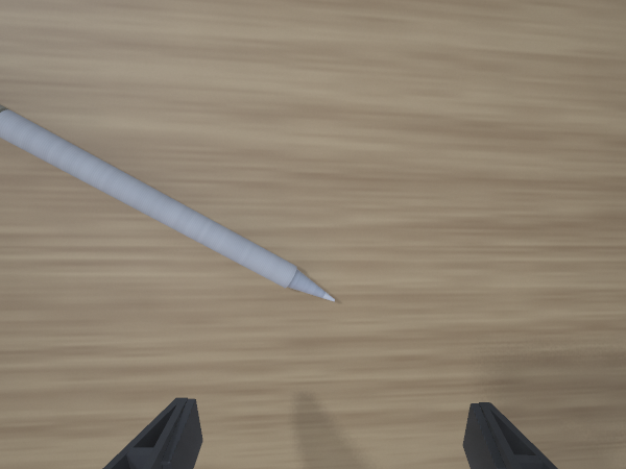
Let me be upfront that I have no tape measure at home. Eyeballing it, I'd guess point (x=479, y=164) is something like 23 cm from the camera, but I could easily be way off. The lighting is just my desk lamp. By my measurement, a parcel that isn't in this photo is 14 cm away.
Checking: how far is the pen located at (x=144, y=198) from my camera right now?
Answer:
around 14.2 cm
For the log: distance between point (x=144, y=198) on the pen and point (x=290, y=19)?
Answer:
around 8.2 cm
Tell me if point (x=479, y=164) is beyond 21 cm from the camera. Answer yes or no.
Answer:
no
